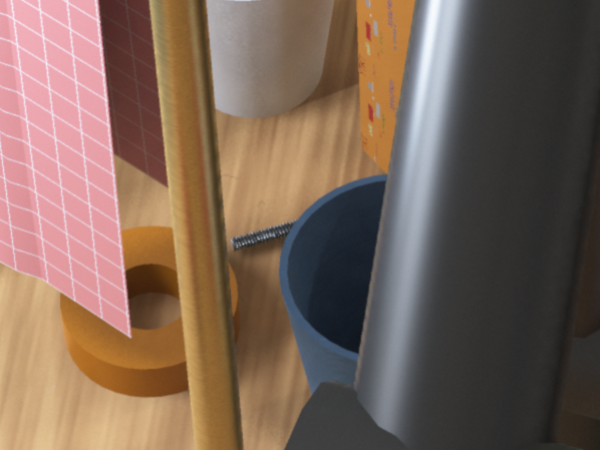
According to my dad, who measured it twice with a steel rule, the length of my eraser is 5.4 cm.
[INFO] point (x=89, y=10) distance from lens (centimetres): 98.5
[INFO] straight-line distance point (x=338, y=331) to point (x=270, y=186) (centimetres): 10.7
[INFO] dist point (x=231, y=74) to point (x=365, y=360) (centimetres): 64.3
